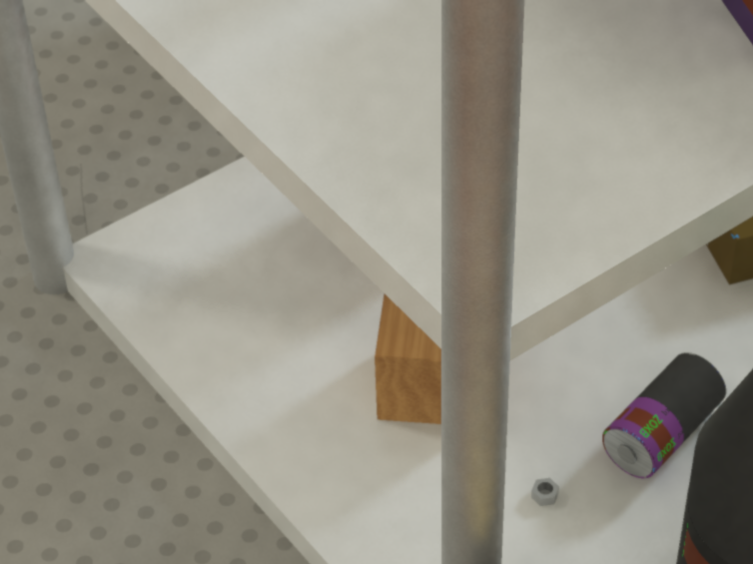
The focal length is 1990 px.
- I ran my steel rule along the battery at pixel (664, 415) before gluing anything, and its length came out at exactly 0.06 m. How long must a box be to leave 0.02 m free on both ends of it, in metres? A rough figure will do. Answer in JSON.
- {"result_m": 0.1}
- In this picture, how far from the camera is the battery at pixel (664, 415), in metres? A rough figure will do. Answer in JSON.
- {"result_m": 0.84}
